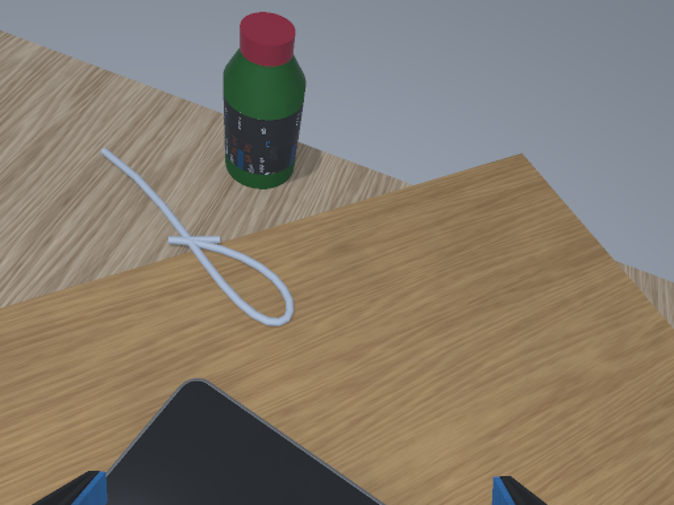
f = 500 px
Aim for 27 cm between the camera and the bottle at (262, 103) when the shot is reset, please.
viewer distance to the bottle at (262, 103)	28.2 cm
